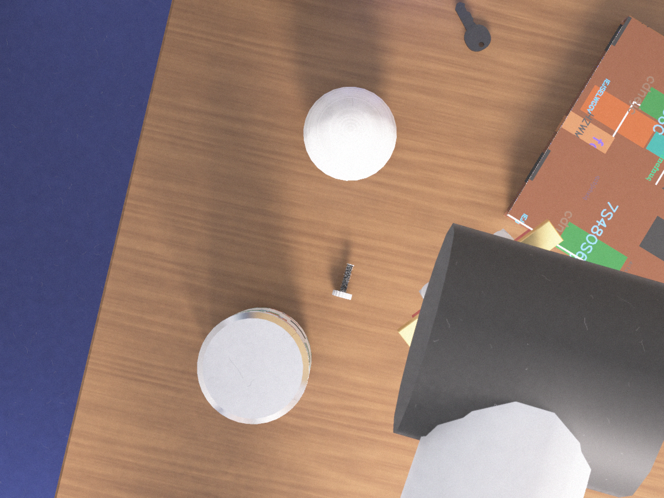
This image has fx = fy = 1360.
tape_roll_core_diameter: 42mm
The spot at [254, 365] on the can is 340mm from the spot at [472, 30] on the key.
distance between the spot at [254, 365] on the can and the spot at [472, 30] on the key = 340mm
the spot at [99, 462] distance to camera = 1120mm
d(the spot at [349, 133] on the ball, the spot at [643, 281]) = 375mm
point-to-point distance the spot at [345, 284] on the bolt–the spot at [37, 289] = 922mm
